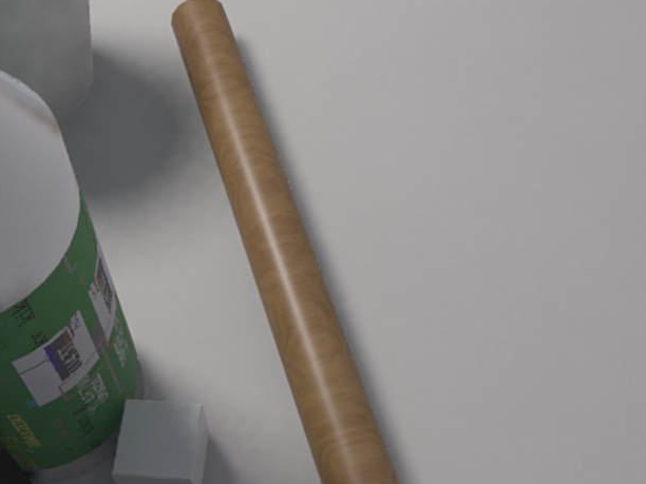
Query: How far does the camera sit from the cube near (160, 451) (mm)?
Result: 307
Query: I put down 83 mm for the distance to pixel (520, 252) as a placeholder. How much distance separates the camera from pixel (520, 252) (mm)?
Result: 380
